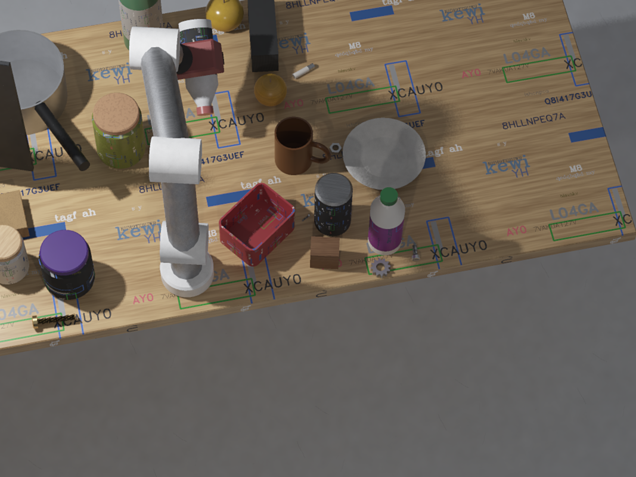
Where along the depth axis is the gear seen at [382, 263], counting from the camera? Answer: 355 centimetres
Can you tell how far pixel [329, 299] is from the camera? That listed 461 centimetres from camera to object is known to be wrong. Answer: 424 centimetres
